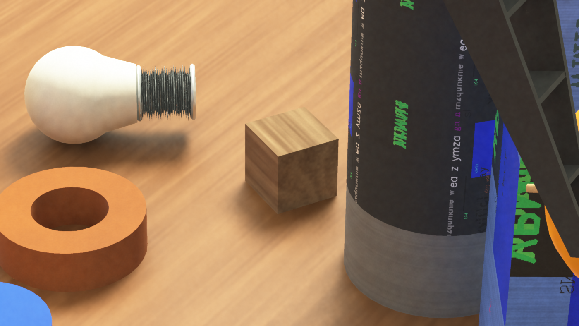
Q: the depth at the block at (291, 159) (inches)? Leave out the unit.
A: 33.8
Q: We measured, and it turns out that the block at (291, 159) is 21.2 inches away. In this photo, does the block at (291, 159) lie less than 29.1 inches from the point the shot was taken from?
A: Yep
